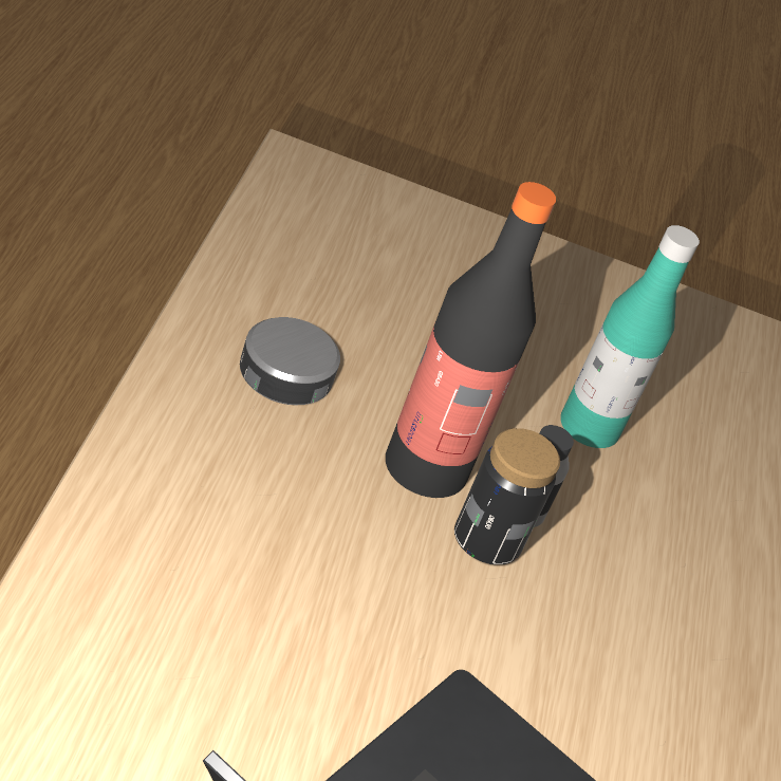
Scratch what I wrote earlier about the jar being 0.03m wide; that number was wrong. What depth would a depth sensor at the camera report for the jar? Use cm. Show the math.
Actual size ≈ 5.9 cm
Edge pixels: (475, 481), (541, 512)
Size in the image = √((541 - 475)² + (512 - 481)²) = 73 px
Focal length ≈ 1580 px
Distance from the camera = focal length · actual size / size in the image = 1580 · 5.9 / 73 = 127.7 cm
